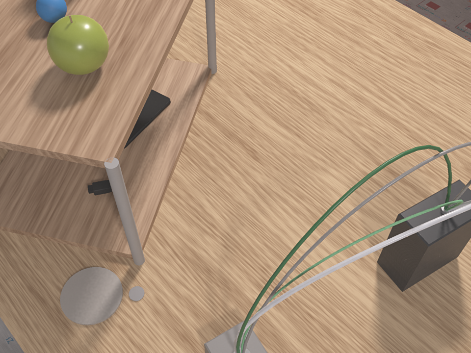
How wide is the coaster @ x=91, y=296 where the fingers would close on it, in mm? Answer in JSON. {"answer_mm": 89}
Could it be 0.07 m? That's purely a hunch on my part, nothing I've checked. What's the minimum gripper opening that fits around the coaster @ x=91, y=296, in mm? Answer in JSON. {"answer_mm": 89}
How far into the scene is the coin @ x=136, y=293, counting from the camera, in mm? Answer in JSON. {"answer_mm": 802}
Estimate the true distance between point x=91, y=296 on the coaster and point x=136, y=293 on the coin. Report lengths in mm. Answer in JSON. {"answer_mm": 65}
